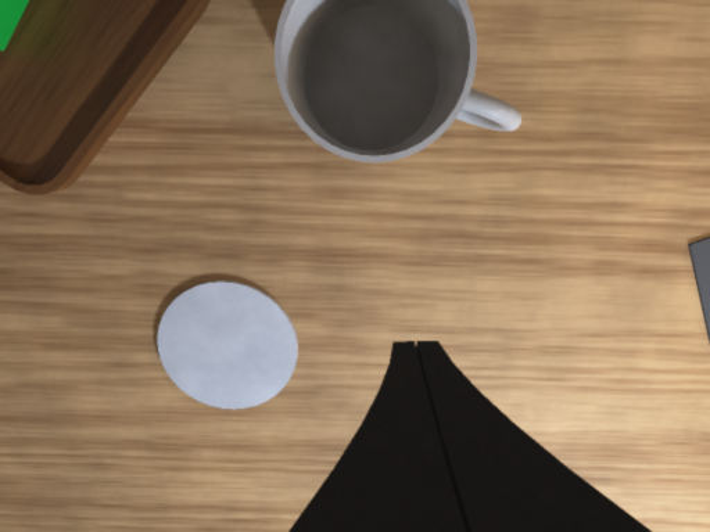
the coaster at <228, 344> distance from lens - 31.9 cm
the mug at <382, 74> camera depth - 26.8 cm
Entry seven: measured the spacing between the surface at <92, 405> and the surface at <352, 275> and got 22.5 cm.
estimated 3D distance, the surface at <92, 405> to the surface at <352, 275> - 22.5 cm
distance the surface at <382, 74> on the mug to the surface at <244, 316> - 18.3 cm
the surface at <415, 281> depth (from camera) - 30.8 cm
